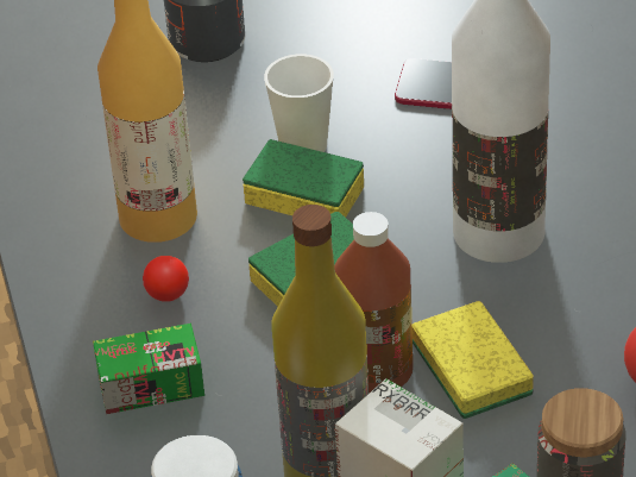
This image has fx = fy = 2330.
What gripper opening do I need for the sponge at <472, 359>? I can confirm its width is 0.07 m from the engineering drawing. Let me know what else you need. 0.07 m
